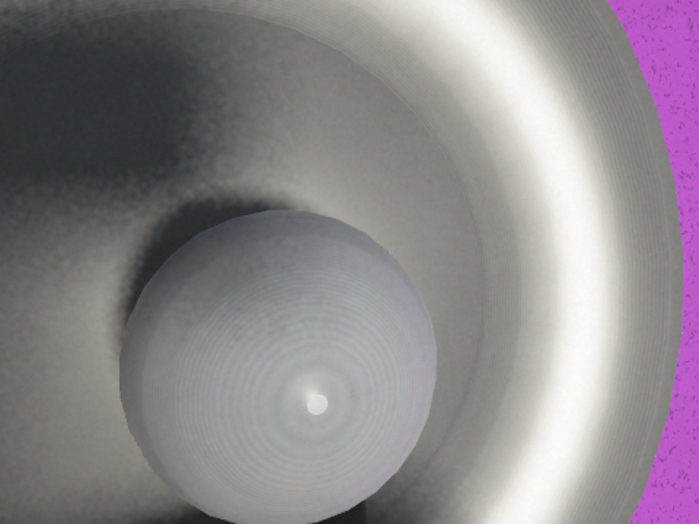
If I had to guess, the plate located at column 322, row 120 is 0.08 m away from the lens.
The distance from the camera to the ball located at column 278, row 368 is 0.06 m.
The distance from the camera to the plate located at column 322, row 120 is 0.1 m.
